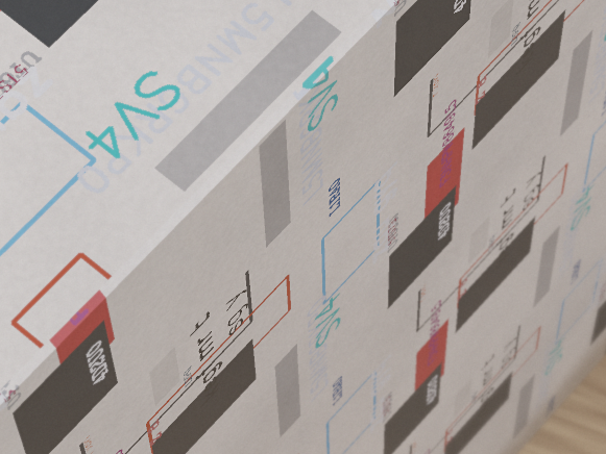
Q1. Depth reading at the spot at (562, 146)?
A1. Roughly 14.2 inches.

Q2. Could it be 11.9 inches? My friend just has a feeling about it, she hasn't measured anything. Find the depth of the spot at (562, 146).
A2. I'd estimate 14.2 inches.

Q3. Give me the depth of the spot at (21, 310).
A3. The spot at (21, 310) sits about 10 inches away.

